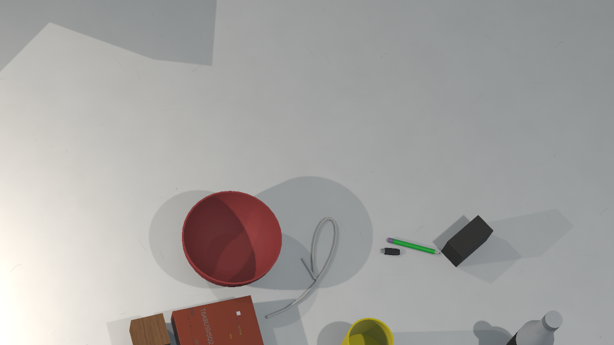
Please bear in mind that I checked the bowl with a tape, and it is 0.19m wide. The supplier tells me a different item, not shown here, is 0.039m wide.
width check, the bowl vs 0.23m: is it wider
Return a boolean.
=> false
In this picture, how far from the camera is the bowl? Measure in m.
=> 2.89
